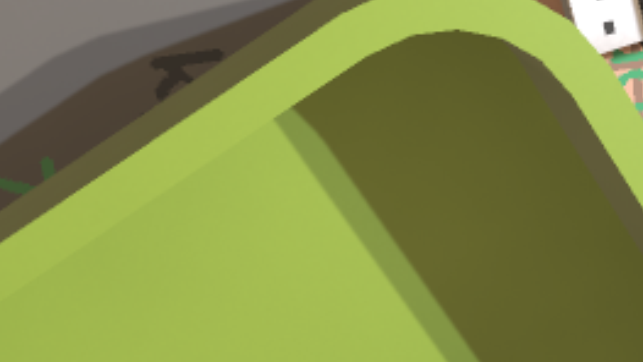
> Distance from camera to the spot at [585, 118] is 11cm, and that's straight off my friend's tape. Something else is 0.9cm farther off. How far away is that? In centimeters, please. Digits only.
11.9
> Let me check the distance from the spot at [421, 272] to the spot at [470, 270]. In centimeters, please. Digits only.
0.7
